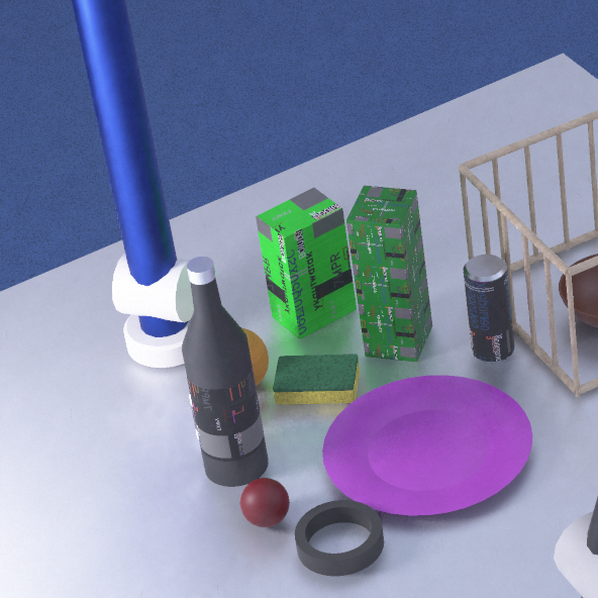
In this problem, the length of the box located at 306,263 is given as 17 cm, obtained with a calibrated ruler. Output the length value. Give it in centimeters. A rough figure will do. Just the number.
17
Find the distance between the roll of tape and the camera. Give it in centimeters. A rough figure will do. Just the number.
291
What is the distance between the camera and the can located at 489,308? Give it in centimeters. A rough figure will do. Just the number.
313
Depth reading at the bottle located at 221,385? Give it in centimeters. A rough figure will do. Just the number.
296
